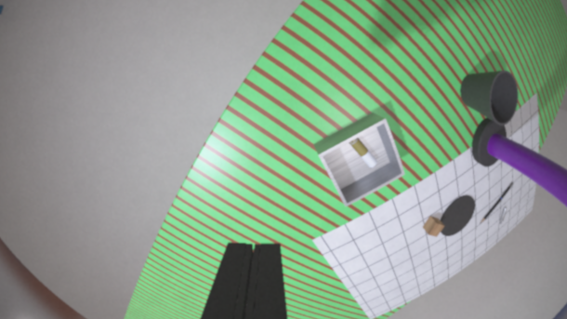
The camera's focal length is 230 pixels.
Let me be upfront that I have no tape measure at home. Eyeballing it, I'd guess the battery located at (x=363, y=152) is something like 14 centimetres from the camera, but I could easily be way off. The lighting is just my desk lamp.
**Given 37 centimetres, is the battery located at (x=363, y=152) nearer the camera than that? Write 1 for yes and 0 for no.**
1

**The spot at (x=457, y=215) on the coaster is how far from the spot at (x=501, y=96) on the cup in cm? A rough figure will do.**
Approx. 24 centimetres.

